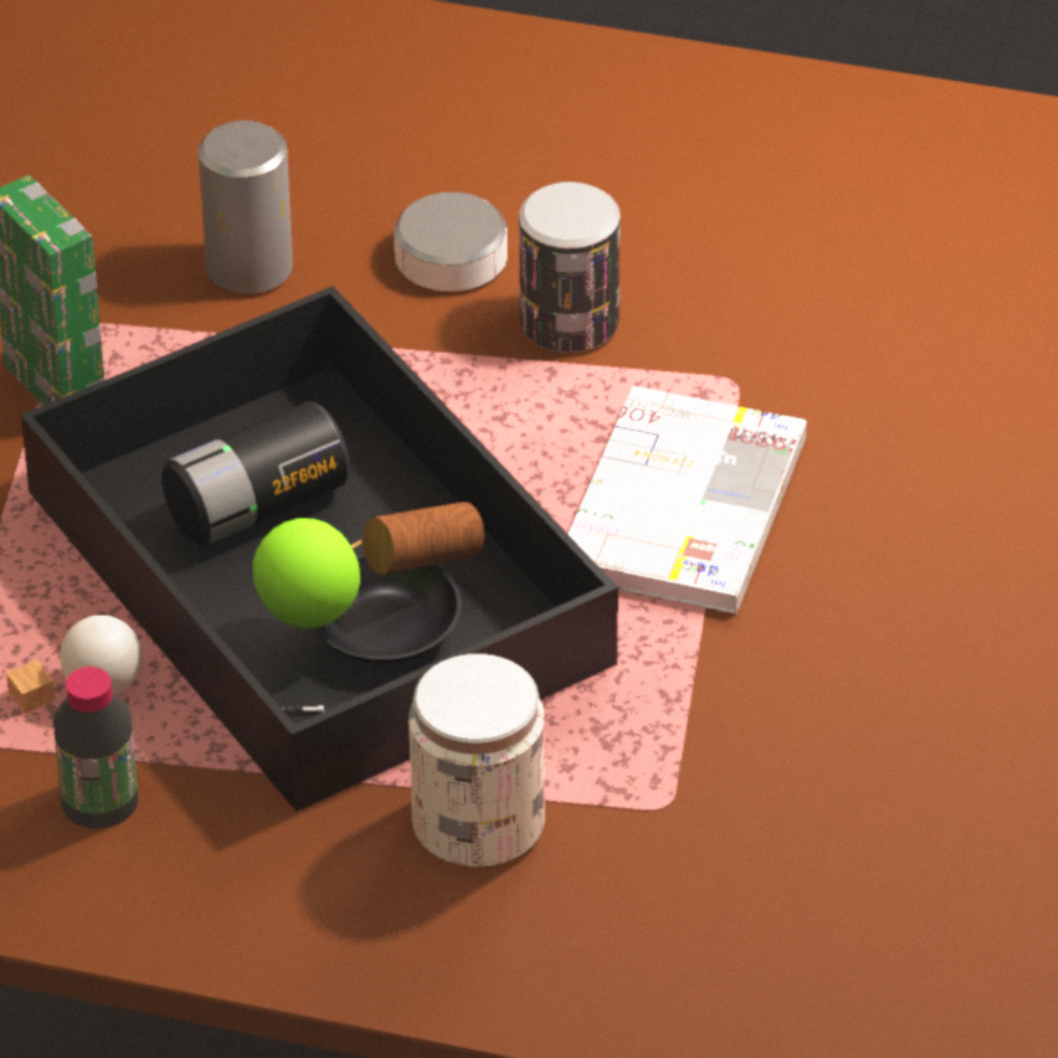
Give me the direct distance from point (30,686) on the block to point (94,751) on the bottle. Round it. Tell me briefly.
roughly 14 centimeters
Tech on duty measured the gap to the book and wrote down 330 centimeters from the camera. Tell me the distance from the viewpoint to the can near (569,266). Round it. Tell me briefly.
It's 338 centimeters away.
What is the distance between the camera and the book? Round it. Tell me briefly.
Based on your figure, 330 centimeters.
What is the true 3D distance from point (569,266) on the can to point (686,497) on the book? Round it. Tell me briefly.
19 centimeters
